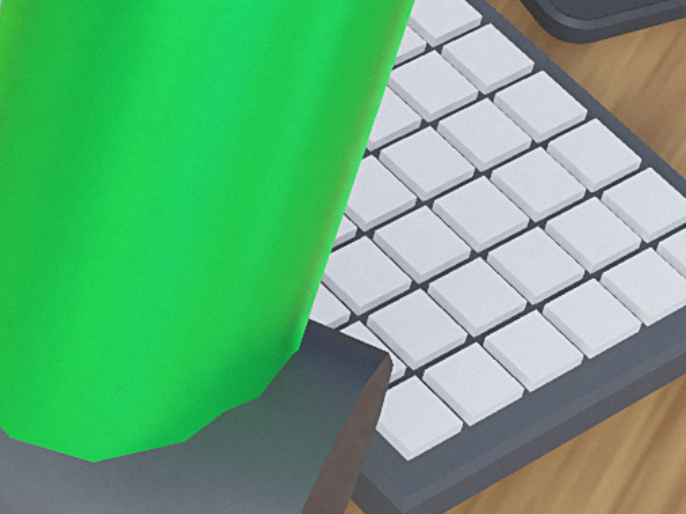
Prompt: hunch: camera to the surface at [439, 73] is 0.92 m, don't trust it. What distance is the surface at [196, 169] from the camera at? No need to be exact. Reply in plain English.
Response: About 0.54 m from the camera.

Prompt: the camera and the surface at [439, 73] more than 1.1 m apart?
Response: nope

